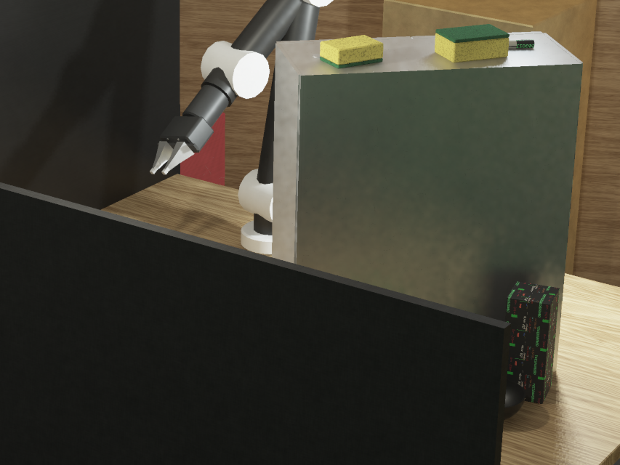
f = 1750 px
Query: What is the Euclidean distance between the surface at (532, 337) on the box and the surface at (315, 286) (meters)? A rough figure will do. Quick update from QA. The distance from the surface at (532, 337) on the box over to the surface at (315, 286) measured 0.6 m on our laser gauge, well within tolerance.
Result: 0.6 m
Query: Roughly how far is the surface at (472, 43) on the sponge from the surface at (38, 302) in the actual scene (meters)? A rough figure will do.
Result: 0.8 m
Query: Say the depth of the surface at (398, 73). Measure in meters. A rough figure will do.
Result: 2.7 m
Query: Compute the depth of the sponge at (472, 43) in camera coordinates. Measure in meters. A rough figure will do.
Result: 2.8 m
